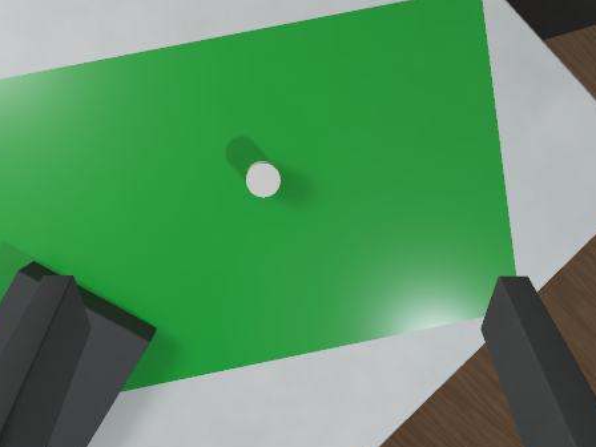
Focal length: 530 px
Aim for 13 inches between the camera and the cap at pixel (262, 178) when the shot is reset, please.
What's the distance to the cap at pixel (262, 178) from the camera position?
approximately 15.8 inches
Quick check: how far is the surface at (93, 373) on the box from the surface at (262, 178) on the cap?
approximately 8 inches
